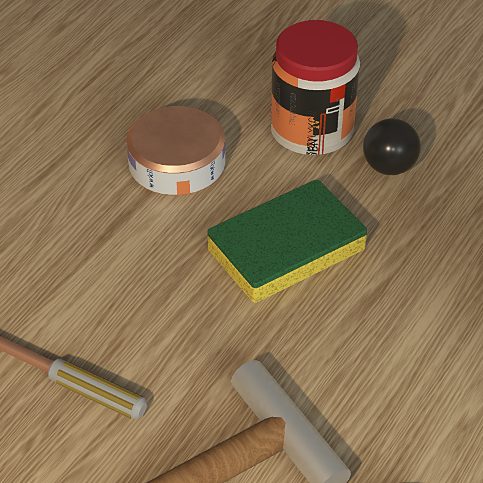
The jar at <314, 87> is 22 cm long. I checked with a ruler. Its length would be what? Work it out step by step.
True size ≈ 22.0 cm (as stated)
No estimate is needed, so the answer is 22.0 cm.
